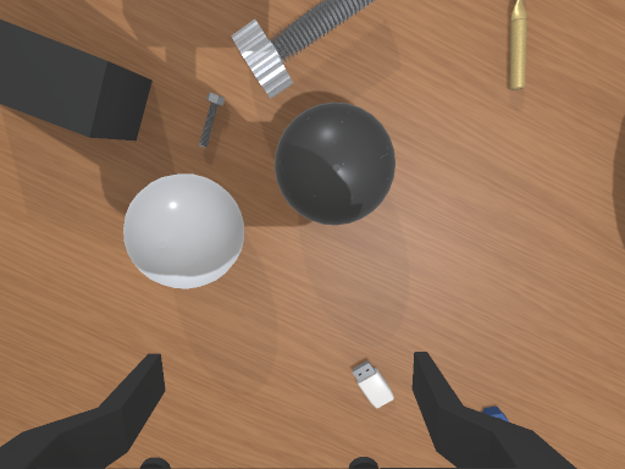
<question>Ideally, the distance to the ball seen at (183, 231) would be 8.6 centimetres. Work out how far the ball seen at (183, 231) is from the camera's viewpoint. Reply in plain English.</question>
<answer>Close to 18.8 centimetres.</answer>
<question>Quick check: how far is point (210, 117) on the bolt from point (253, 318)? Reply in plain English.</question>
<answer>It's about 13.8 centimetres.</answer>
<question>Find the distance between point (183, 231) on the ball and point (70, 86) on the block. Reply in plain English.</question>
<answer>9.3 centimetres or so.</answer>
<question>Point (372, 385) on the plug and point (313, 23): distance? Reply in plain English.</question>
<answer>About 23.3 centimetres, straight-line.</answer>
